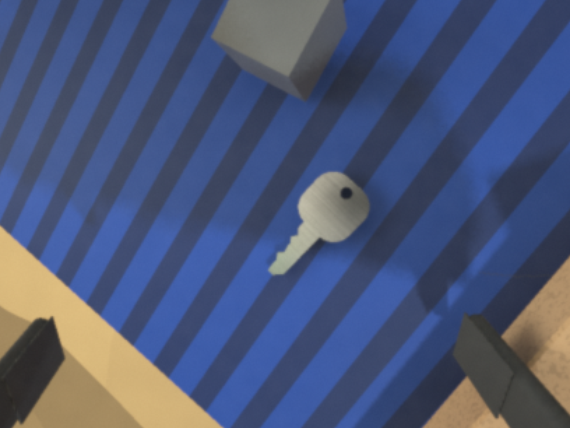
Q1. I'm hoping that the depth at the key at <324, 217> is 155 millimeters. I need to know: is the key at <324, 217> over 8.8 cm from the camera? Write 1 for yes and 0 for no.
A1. 1

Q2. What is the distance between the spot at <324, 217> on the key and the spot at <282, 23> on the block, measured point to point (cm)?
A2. 5.8

